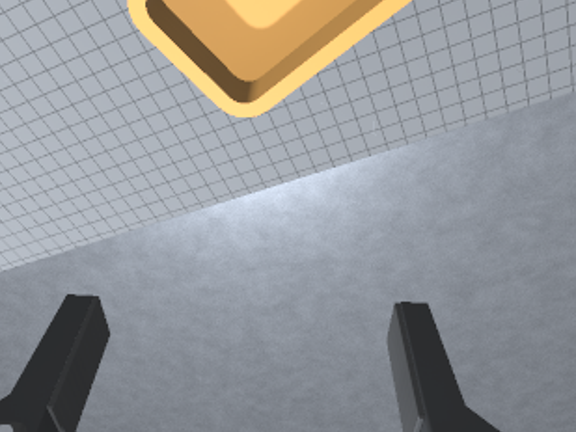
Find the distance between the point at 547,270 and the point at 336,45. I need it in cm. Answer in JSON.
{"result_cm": 152.5}
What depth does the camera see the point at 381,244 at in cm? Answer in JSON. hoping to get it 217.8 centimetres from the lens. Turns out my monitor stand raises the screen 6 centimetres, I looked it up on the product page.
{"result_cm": 144.2}
